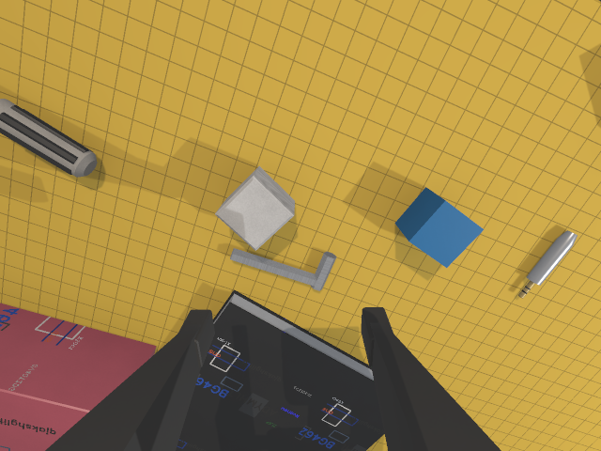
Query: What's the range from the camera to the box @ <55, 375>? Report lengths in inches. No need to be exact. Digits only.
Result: 8
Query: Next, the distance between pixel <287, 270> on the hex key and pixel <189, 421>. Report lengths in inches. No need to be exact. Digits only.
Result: 6
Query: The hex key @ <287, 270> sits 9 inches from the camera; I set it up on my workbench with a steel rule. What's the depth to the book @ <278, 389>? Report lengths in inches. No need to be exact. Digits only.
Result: 10
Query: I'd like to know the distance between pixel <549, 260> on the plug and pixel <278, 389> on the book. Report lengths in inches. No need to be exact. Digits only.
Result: 9
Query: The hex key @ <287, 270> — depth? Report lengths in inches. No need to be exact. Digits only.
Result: 9
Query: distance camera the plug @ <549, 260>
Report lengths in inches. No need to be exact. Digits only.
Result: 9
